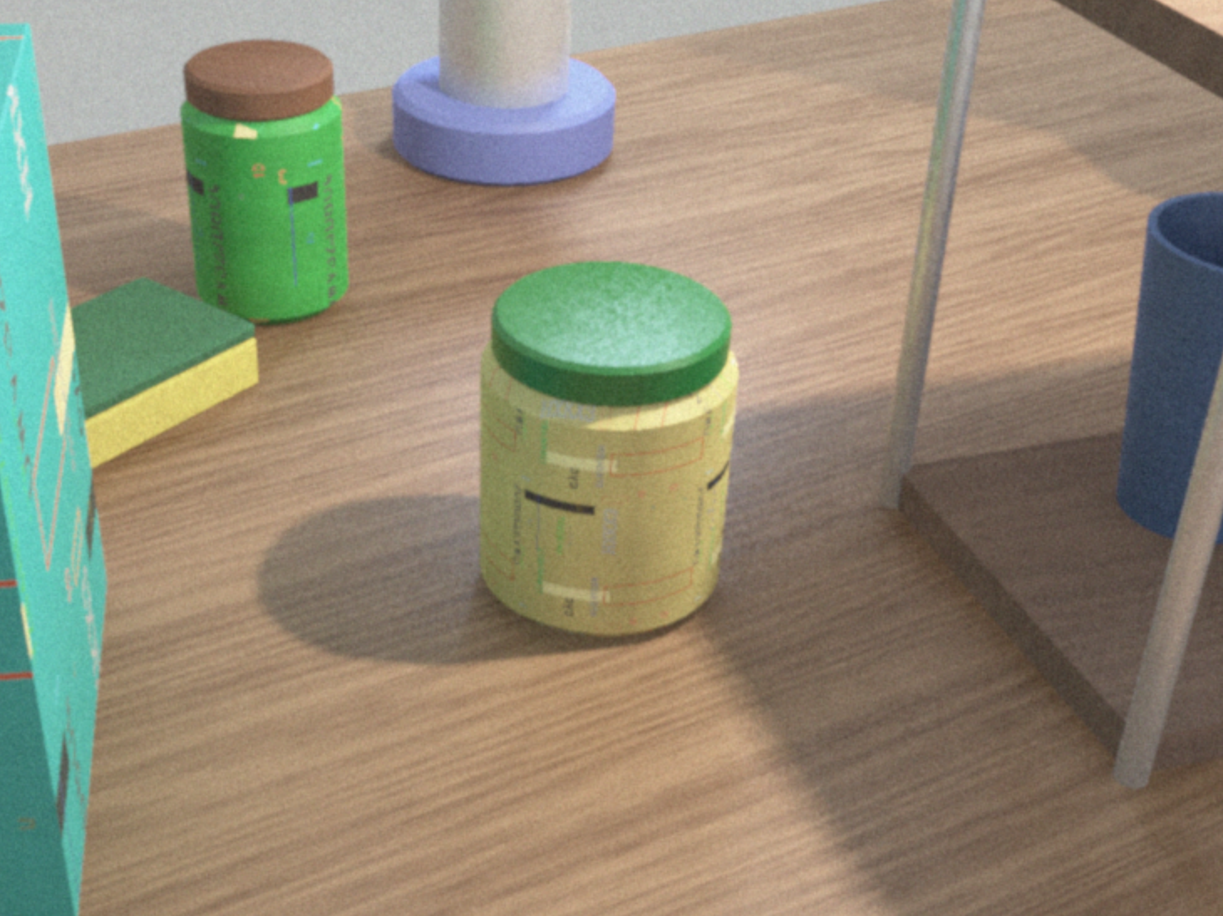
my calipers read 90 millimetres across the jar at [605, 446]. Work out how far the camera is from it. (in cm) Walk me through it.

Actual size: about 9.0 cm, as given
Endpoints: (482, 447), (729, 450)
Apparent size = sqrt((729 - 482)^2 + (450 - 447)^2) = 247 px
Focal length: about 1800 px
Distance = focal length * actual size / apparent size = 1800 * 9.0 / 247 = 65.6 cm
